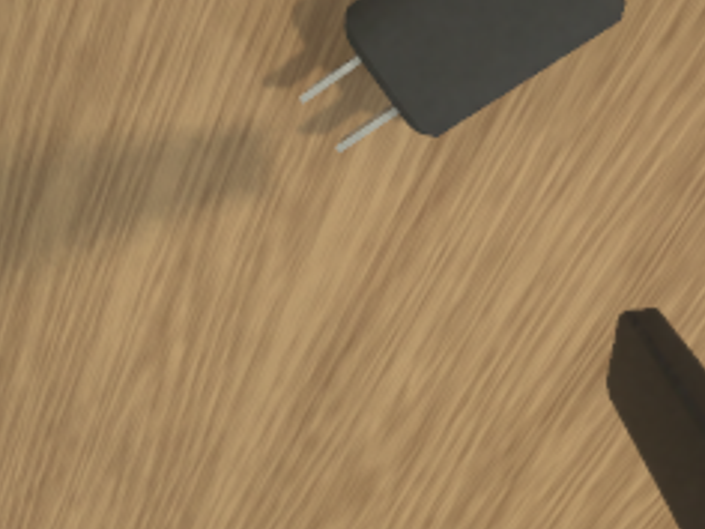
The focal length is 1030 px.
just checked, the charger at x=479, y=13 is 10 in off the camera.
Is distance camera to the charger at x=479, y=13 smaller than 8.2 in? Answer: No
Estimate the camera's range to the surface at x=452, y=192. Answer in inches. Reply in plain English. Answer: The depth of the surface at x=452, y=192 is 11.8 in.
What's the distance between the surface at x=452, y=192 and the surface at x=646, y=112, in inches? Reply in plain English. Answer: Taking depth into account, the surface at x=452, y=192 and the surface at x=646, y=112 are 2.2 in apart.
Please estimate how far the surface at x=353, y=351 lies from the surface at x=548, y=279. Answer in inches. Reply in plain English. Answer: The segment joining the surface at x=353, y=351 and the surface at x=548, y=279 has a length of 2.5 in.
